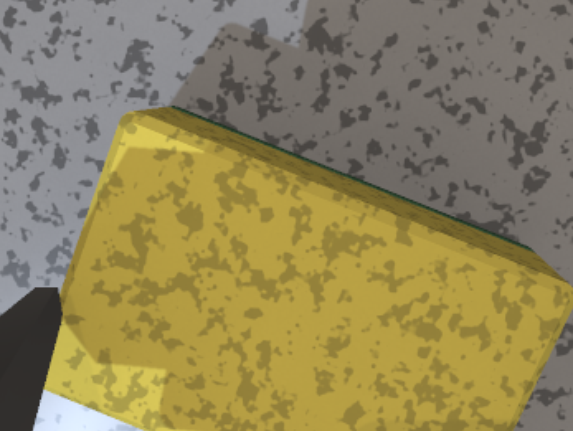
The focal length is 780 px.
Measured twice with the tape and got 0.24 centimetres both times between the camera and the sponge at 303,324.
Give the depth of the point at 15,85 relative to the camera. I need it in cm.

~18.2 centimetres.

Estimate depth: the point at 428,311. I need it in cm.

~14.6 centimetres.

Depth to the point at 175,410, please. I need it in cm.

~15.3 centimetres.

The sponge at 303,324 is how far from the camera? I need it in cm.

It looks closer to 14.8 centimetres, so I'd double-check that 0.24 centimetres.

